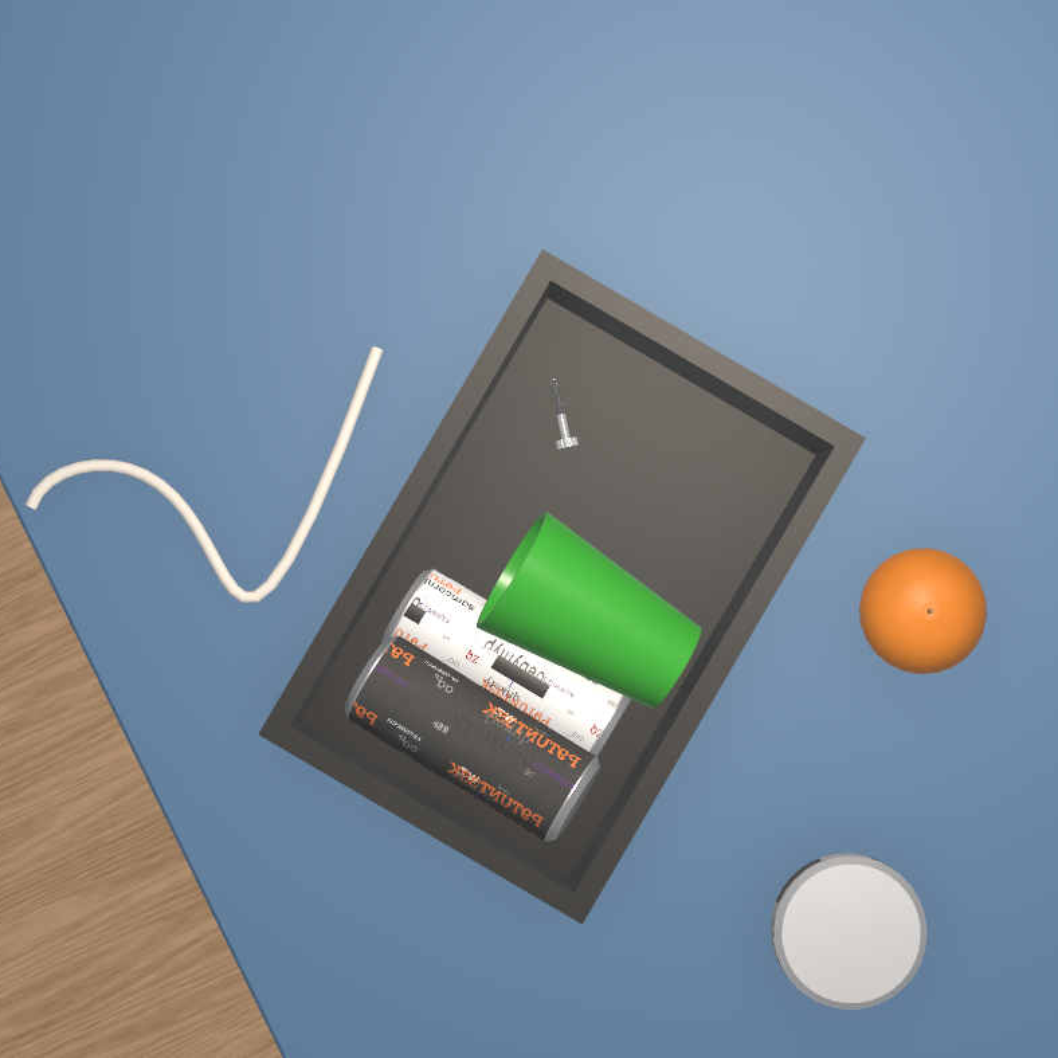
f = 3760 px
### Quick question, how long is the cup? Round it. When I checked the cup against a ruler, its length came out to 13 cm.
13 cm.

